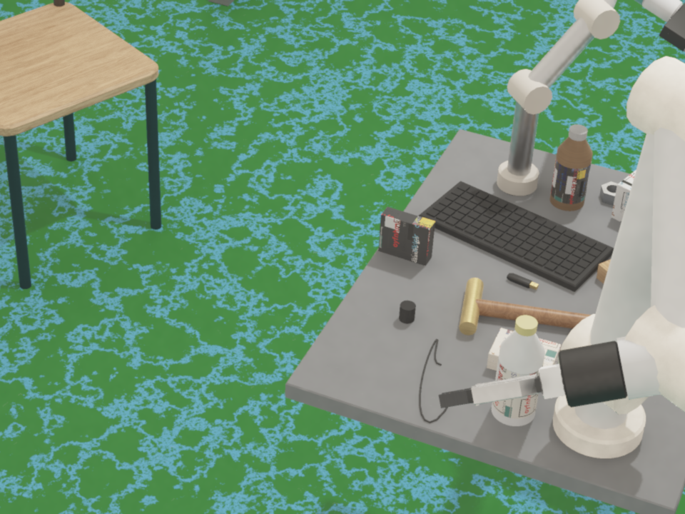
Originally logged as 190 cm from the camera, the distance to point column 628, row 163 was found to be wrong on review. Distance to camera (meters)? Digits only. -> 4.18
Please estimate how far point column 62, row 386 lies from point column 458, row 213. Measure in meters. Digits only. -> 1.19
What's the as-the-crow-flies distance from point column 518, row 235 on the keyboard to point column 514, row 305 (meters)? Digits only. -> 0.19
